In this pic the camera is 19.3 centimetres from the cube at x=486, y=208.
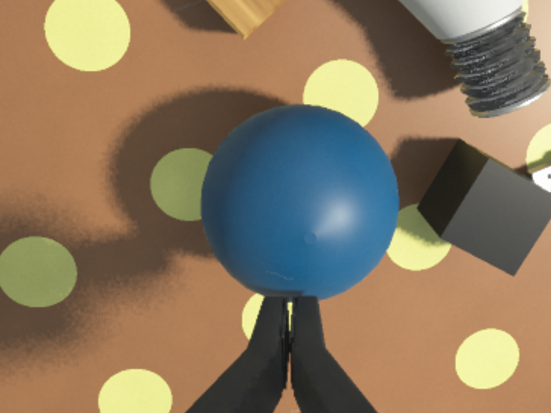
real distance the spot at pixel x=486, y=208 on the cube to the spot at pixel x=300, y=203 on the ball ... 6.5 centimetres.
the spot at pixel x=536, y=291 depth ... 23.4 centimetres.
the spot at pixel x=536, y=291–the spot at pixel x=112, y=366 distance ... 15 centimetres.
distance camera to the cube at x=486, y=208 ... 19.3 centimetres.
